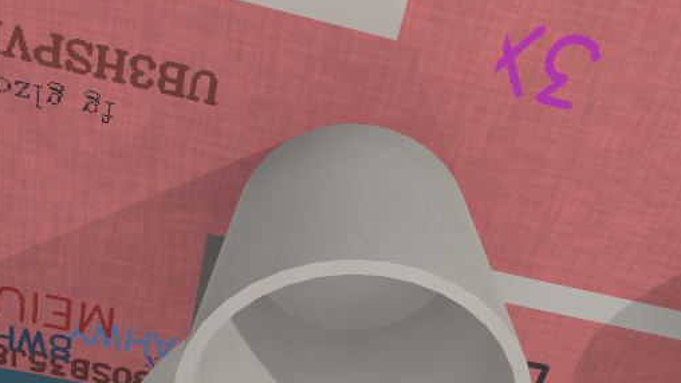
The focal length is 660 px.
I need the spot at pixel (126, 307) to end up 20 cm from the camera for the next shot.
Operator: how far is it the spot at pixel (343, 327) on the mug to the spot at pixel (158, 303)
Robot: 5.9 cm
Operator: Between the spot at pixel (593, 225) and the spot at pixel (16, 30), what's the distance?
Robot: 17.1 cm
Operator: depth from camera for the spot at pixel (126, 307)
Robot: 21.1 cm
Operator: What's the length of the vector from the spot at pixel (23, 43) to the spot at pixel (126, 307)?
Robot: 8.5 cm
